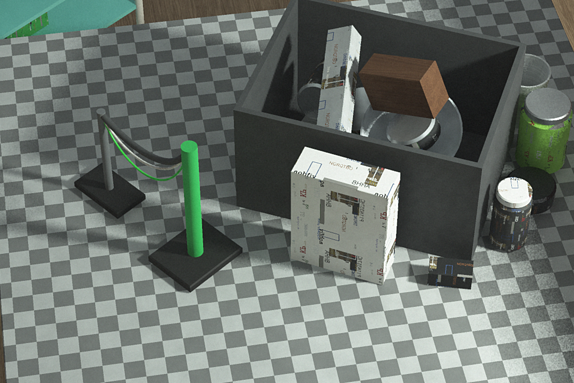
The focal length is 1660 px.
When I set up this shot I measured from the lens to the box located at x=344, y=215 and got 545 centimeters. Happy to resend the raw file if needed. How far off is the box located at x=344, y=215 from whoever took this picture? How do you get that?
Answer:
Depth: about 545.0 cm (given)
So the depth is 545.0 cm.
